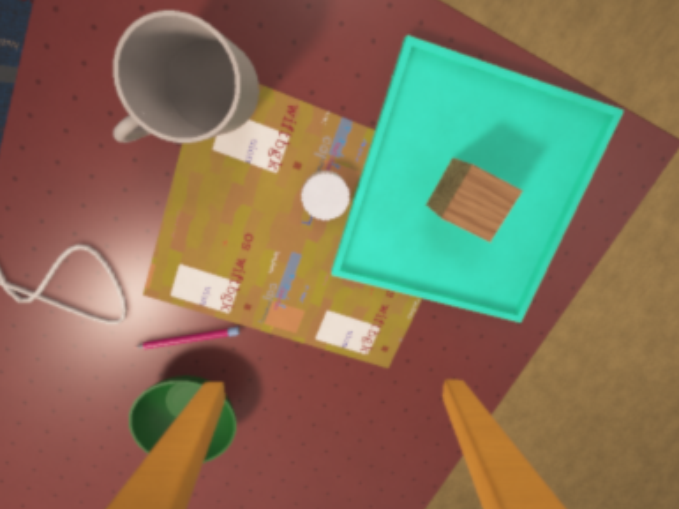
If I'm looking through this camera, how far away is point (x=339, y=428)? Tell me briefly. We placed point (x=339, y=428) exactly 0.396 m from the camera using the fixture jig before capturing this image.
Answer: Depth: 0.396 m.
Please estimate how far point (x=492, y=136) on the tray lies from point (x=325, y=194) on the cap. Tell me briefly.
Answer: 0.14 m
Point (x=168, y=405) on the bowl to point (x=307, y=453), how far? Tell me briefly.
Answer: Straight line: 0.147 m.
